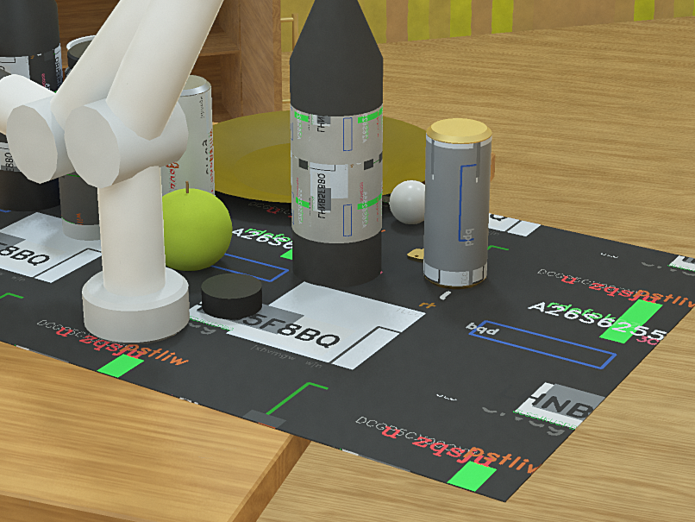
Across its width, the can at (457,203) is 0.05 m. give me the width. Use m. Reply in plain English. 0.05 m
